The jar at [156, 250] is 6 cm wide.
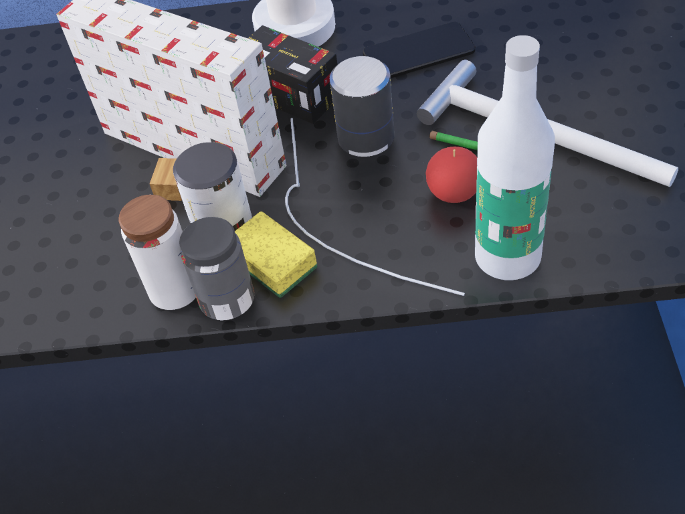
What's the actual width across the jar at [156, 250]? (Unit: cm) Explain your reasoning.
Actual span = 6.0 cm (from the question)
So the width is 6.0 cm.
